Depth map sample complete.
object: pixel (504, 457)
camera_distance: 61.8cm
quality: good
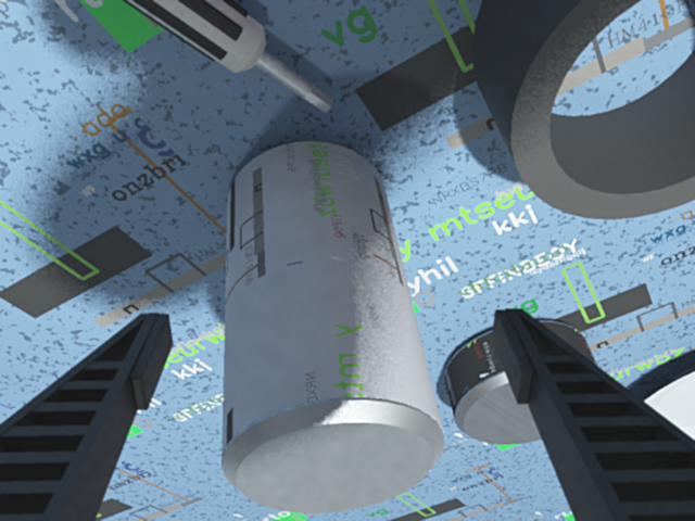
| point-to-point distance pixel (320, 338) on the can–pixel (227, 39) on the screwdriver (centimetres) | 12.5 |
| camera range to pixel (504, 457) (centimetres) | 61.8 |
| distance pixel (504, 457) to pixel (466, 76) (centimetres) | 43.1 |
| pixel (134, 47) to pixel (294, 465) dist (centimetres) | 18.8 |
